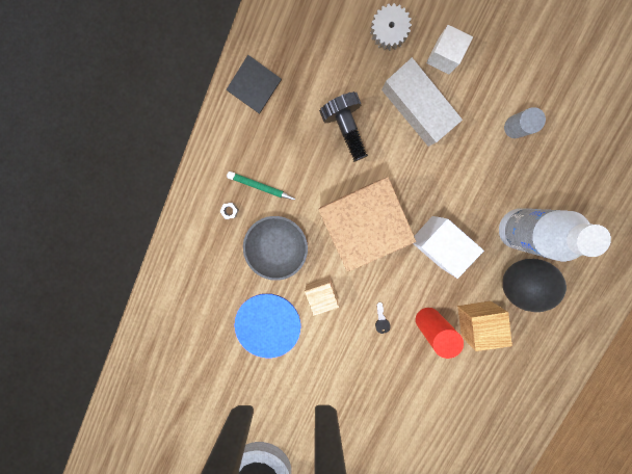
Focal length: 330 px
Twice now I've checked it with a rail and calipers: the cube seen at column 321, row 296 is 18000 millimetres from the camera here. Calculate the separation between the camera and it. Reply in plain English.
That 18000 millimetres doesn't fit this picture. I'd estimate 406 millimetres.
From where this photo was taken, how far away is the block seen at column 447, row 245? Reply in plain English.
Roughly 370 millimetres.
